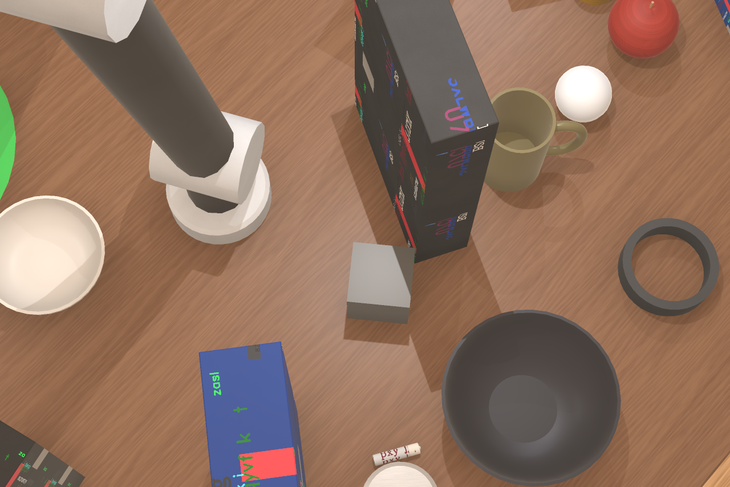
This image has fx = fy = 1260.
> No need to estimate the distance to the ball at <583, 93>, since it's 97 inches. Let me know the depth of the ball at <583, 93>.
97 inches
